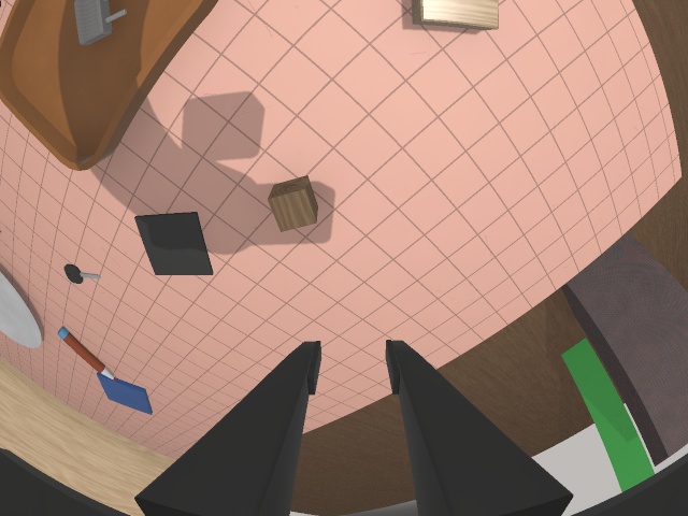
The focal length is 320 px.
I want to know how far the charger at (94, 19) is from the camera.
approx. 13.6 cm
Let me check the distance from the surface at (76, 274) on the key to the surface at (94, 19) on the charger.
approx. 28.1 cm
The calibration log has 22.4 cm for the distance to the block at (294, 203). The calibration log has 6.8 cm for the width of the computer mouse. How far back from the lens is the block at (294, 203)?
22.4 cm
